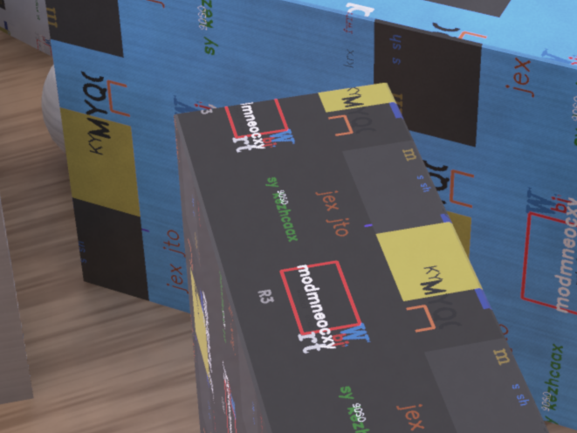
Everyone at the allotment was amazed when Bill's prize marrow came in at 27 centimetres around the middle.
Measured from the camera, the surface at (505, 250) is 59 centimetres away.
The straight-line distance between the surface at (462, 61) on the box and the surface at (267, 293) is 18 centimetres.
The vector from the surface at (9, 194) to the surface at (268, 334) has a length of 38 centimetres.
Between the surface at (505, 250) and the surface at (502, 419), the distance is 23 centimetres.
